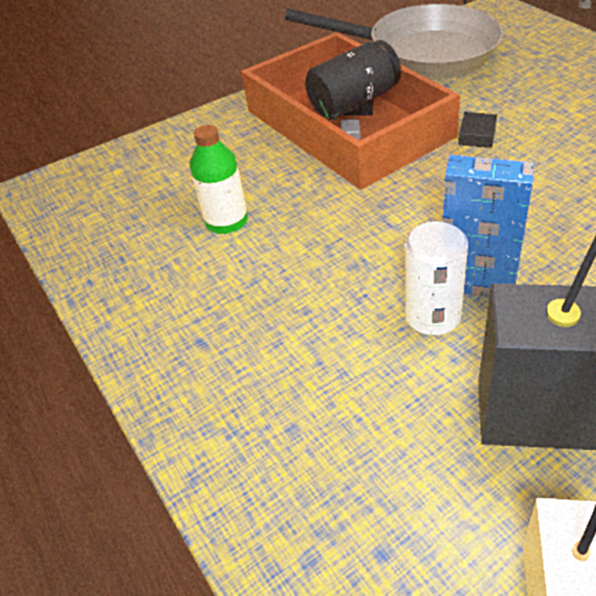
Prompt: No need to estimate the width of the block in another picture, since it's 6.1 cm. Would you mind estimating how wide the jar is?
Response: roughly 7.7 cm

